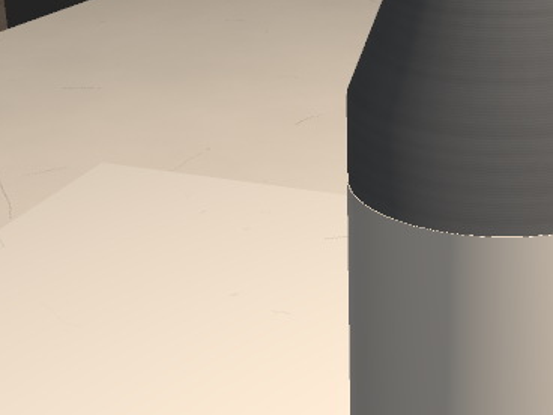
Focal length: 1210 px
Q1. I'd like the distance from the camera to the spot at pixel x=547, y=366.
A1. 190 mm

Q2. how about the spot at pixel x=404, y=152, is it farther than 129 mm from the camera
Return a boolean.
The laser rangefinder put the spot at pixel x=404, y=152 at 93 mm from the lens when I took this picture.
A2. false

